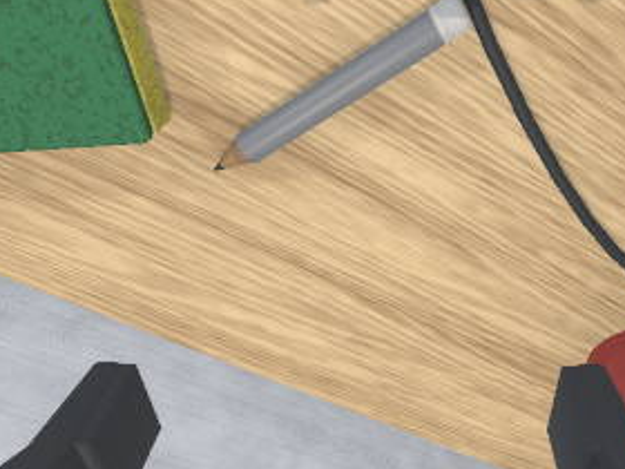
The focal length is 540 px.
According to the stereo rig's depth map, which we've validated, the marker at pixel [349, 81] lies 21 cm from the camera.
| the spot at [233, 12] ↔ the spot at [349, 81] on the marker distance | 5 cm |
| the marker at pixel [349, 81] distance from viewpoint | 21 cm |
